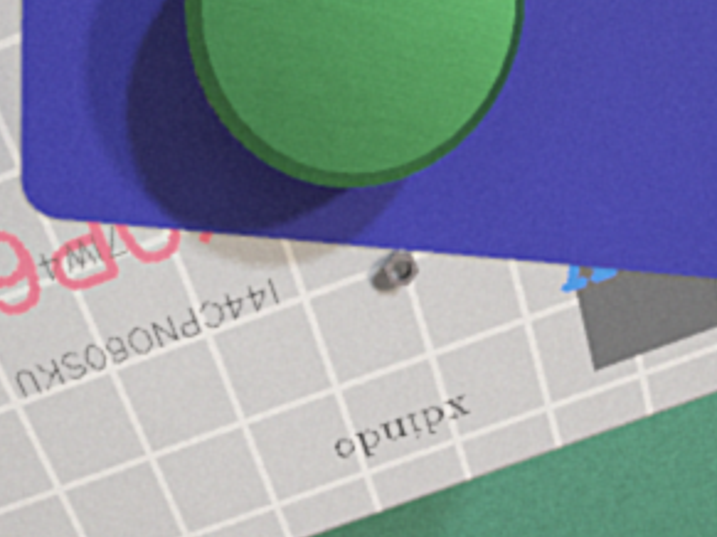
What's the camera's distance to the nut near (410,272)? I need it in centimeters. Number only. 25.9
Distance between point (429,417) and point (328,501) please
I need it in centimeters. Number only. 4.5
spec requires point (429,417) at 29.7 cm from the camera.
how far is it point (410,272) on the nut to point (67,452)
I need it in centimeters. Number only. 12.4
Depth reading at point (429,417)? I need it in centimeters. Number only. 27.4
